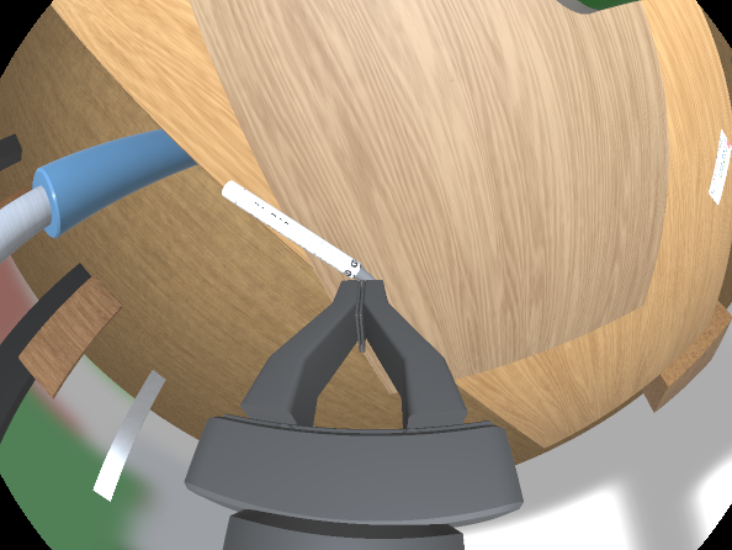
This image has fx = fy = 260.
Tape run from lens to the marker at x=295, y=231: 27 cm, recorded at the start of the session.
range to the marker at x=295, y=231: 27 cm
